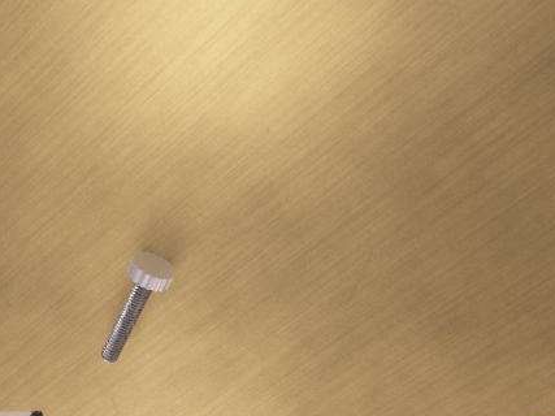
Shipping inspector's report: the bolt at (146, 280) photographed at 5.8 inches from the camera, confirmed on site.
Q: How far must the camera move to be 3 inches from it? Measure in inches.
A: 2.8 inches
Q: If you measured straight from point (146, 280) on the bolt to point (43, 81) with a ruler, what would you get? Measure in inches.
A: 2.2 inches
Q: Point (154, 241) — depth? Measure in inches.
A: 6.2 inches
